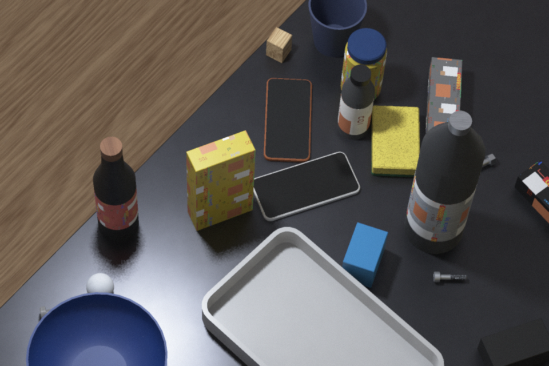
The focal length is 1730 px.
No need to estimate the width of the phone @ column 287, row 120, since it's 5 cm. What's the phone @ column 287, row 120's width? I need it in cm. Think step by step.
Physical size = 5.0 cm, as given
Answer: 5.0 cm
